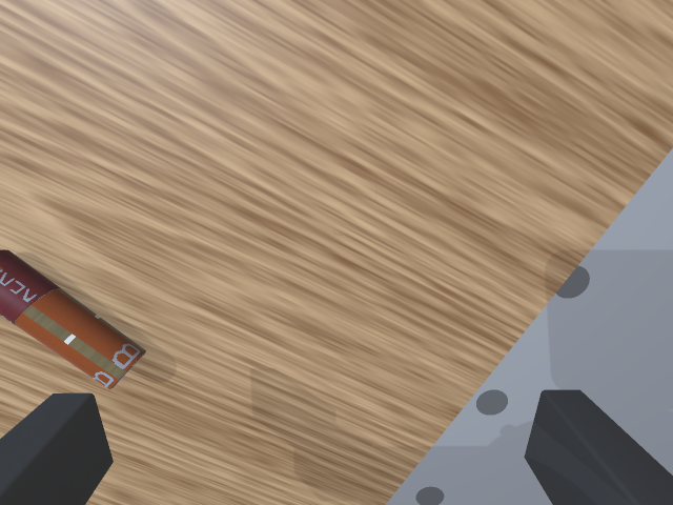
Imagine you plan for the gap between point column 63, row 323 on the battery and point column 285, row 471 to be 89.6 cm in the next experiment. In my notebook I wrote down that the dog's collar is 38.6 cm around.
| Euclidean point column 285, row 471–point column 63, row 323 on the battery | 9.3 cm |
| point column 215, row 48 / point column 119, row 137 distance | 3.6 cm |
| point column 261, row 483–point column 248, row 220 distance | 10.5 cm |
